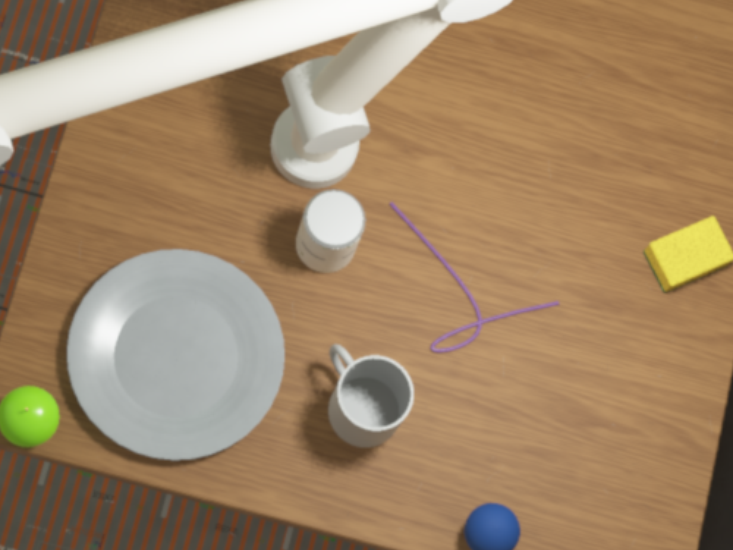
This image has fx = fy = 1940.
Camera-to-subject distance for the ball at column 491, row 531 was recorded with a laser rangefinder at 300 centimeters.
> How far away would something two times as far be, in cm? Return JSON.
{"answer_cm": 600}
